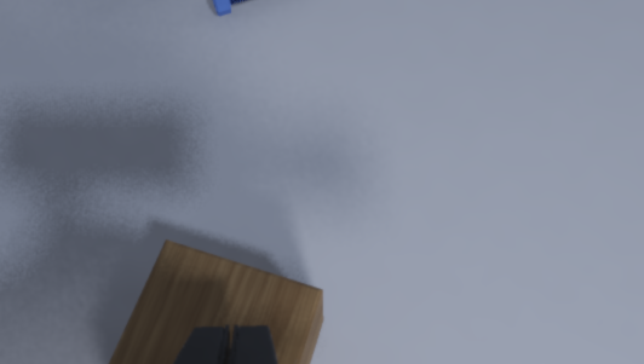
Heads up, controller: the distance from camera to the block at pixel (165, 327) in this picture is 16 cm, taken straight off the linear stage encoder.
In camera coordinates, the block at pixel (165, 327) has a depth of 16 cm.
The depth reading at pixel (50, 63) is 28 cm.
